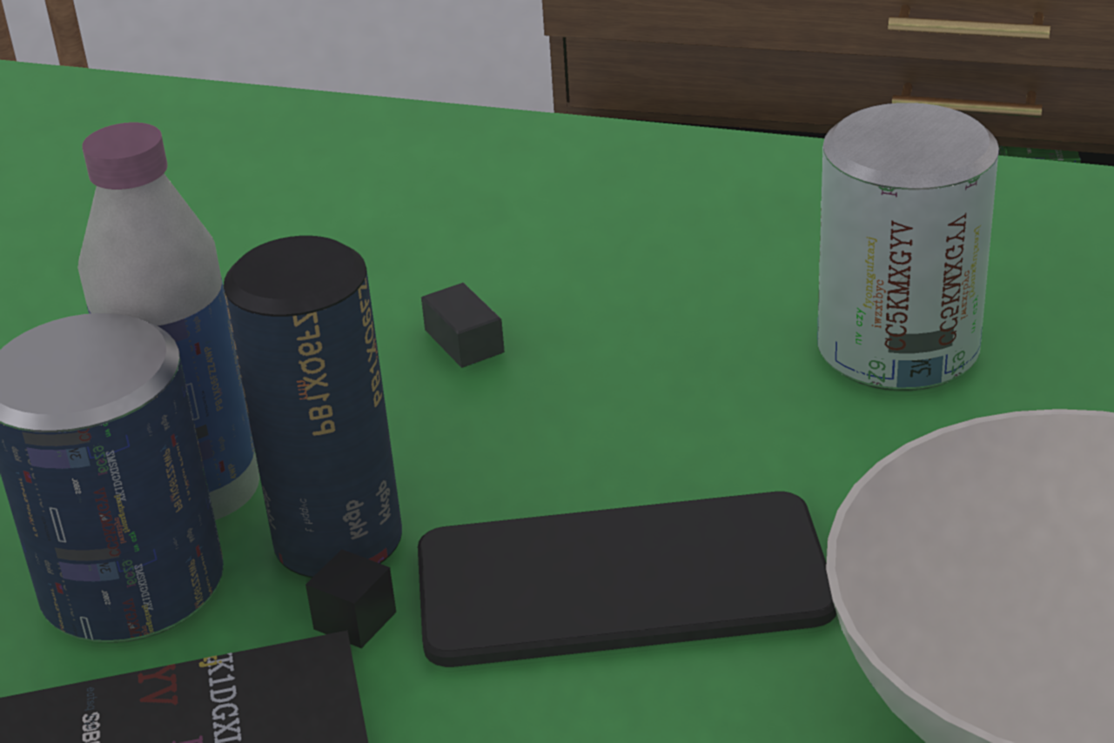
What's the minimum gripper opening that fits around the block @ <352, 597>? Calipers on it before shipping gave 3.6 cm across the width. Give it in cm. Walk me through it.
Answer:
Actual size = 3.6 cm (from the question)
No estimate is needed, so the answer is 3.6 cm.
